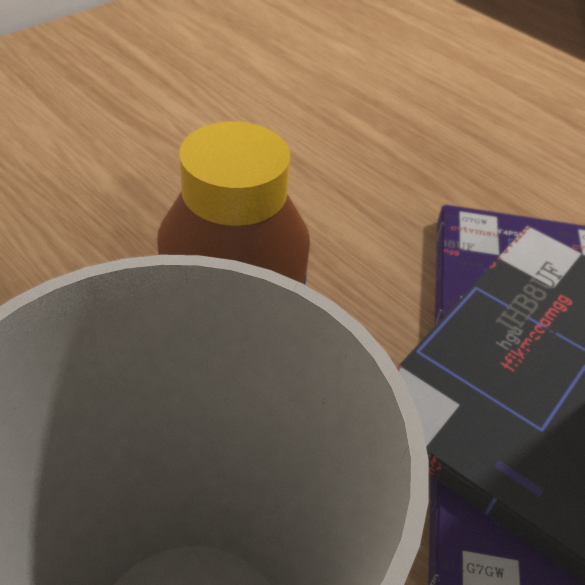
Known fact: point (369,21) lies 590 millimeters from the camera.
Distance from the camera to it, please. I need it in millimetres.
590 millimeters.
